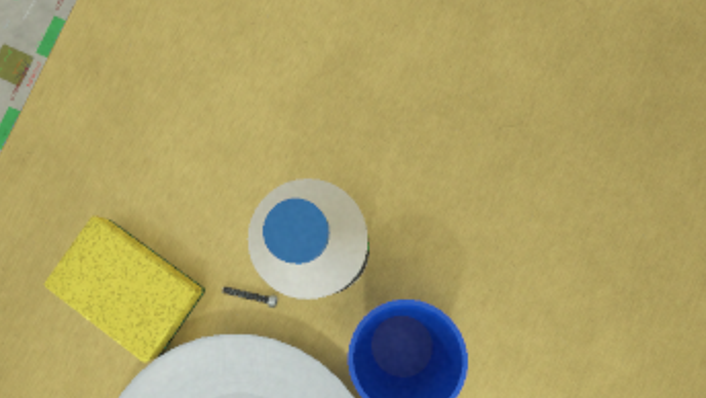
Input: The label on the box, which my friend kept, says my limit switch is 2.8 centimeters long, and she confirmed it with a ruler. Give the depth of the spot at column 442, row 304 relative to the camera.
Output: 44.3 centimeters.
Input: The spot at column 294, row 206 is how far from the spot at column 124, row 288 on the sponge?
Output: 19.6 centimeters.
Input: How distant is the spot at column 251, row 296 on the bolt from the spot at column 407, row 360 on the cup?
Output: 11.6 centimeters.
